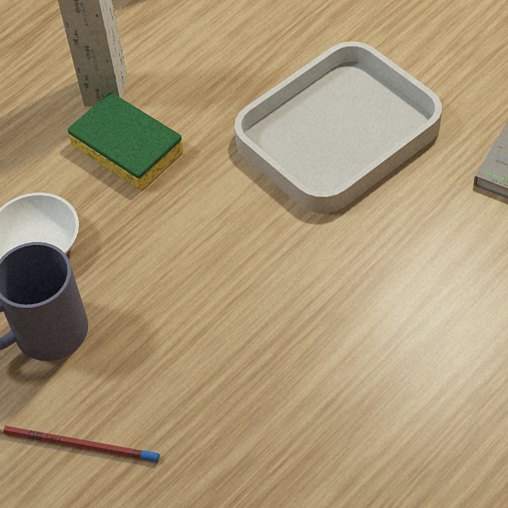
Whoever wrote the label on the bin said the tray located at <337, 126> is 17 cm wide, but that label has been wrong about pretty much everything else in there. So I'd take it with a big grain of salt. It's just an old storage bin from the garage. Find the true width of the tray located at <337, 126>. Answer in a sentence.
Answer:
I'd say 18 cm.
